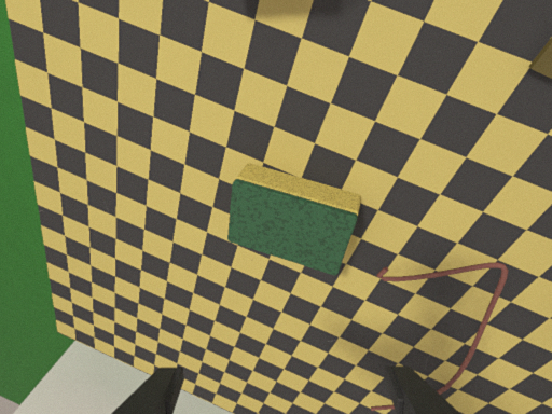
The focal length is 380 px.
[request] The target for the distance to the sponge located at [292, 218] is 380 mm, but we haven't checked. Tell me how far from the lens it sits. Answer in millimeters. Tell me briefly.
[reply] Somewhere near 289 mm.
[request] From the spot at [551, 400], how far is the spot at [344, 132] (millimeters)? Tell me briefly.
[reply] Somewhere around 334 mm.
